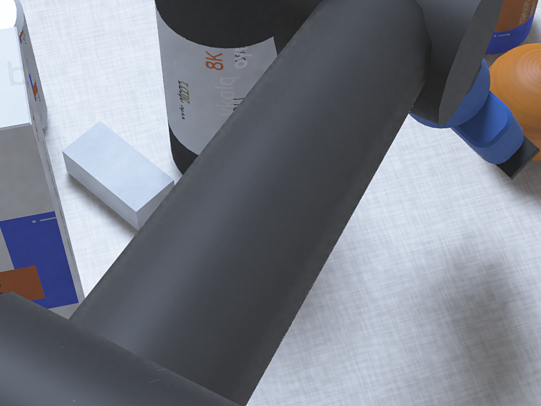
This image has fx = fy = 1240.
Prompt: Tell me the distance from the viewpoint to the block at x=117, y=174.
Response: About 83.2cm.

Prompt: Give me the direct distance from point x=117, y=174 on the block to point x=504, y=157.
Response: About 26.8cm.

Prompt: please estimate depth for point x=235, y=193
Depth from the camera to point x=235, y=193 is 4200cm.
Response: About 40.3cm, going by the photo. Is 4200cm a typo?

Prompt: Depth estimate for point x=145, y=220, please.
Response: About 83.4cm.

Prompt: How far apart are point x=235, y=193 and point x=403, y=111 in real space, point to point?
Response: About 12.4cm.

